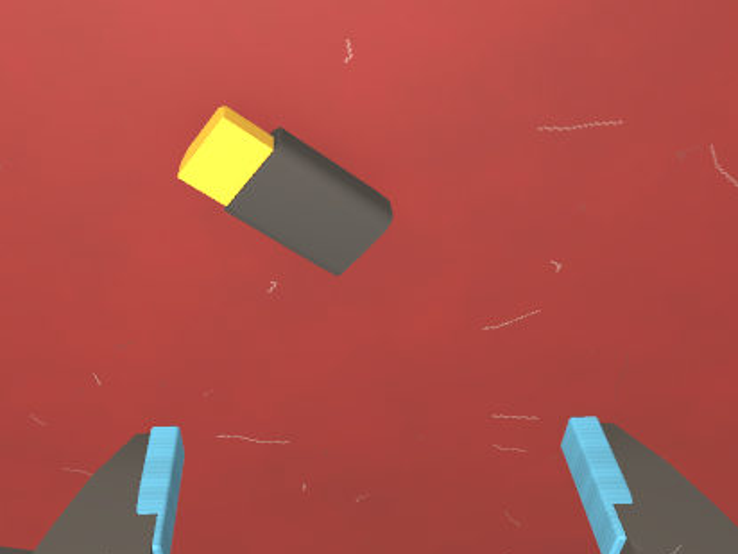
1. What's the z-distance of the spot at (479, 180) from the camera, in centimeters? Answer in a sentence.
The distance between the lens and the spot at (479, 180) is 19.5 cm.
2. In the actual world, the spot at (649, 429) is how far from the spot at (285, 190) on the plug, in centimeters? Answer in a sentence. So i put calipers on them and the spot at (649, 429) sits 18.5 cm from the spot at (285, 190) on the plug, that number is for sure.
As the crow flies, the spot at (285, 190) on the plug to the spot at (649, 429) is 18.5 cm.
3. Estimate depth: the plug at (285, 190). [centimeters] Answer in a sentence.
The camera is separated from the plug at (285, 190) by 18 cm.
